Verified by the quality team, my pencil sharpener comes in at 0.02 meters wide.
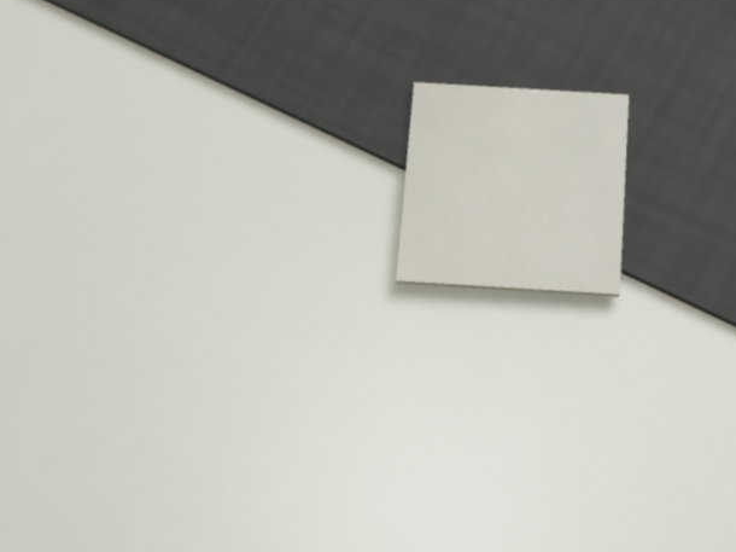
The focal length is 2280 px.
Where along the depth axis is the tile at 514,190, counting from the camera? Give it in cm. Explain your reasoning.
Physical size ≈ 5.6 cm
Edge pixels: (405, 183), (623, 196)
Size in pixels = √((623 - 405)² + (196 - 183)²) = 218 px
Depth = focal length · physical size / size in pixels = 2280 · 5.6 / 218 = 58.6 cm
